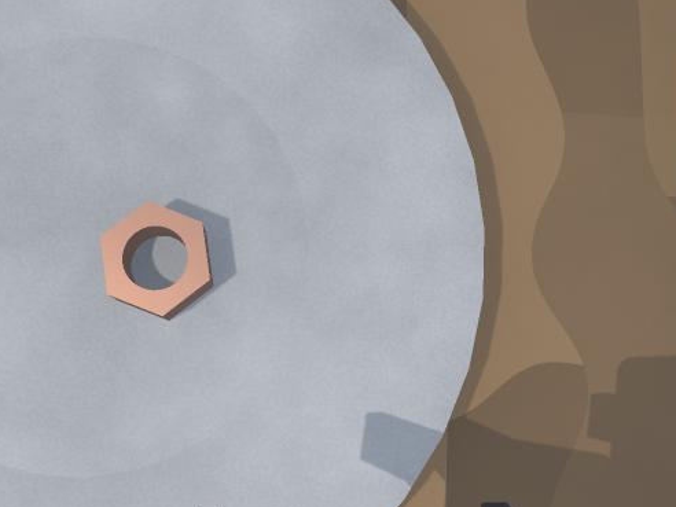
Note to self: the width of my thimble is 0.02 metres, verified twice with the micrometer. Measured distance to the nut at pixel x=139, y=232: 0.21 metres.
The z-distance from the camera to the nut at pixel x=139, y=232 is 0.21 metres.
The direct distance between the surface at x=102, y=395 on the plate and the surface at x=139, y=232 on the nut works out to 0.04 metres.
